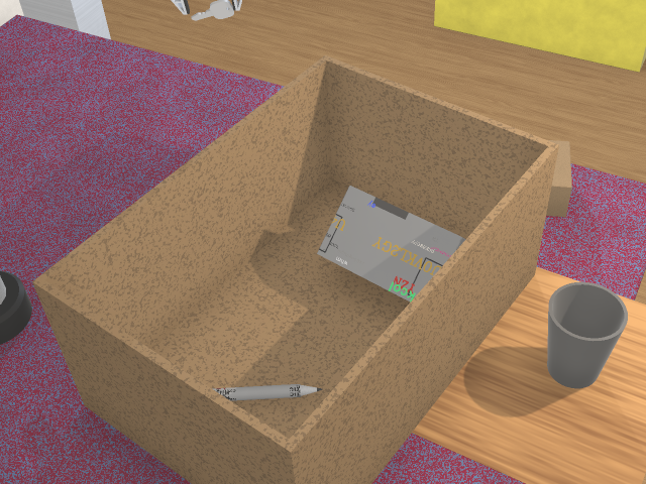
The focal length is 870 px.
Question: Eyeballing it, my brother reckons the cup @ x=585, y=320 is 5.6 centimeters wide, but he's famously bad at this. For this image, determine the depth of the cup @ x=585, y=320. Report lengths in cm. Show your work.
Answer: Physical size ≈ 5.9 cm
Opposite edges: (548, 334), (619, 336)
Apparent size = √((619 - 548)² + (336 - 334)²) = 71 px
Distance = focal length · physical size / apparent size = 870 · 5.9 / 71 = 72.3 cm
